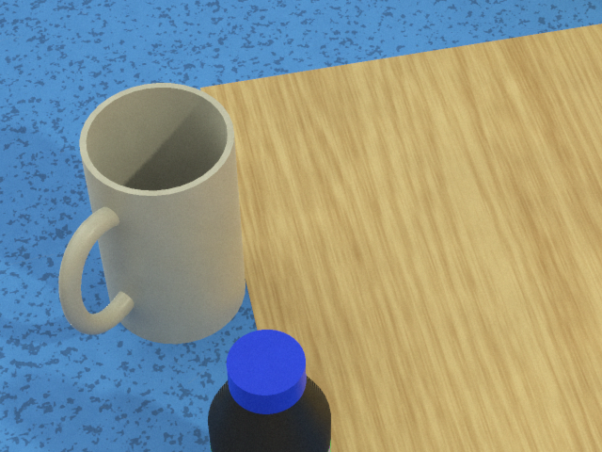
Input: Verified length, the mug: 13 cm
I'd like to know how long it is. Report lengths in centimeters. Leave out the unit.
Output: 13
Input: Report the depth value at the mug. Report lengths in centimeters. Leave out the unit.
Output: 64
